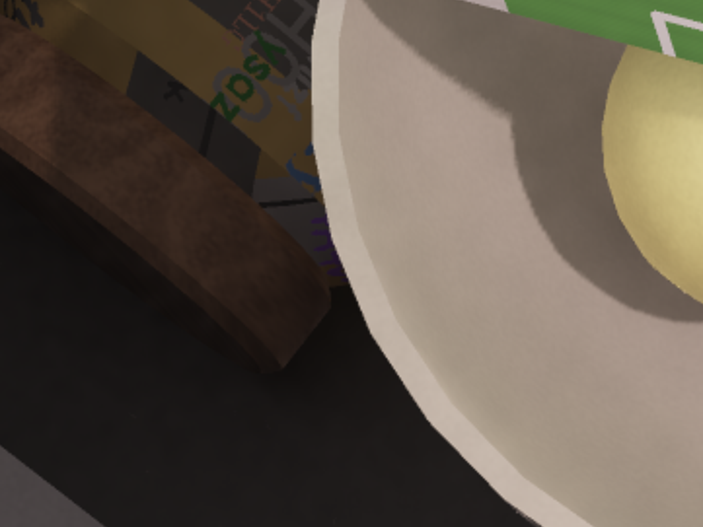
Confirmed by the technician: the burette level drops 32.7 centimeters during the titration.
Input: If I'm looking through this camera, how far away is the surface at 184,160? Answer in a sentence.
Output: The surface at 184,160 sits 42.5 centimeters from the camera.
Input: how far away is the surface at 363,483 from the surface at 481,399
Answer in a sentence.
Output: The direct distance between the surface at 481,399 and the surface at 363,483 works out to 11.7 centimeters.
